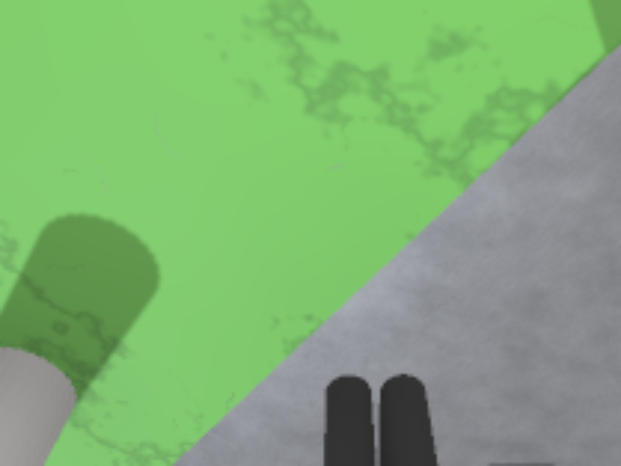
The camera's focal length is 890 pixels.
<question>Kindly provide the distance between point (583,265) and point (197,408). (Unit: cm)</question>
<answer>82.5cm</answer>
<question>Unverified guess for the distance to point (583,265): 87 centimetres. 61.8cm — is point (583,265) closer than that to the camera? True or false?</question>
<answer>false</answer>
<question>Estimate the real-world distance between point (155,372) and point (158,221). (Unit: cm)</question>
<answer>3.4cm</answer>
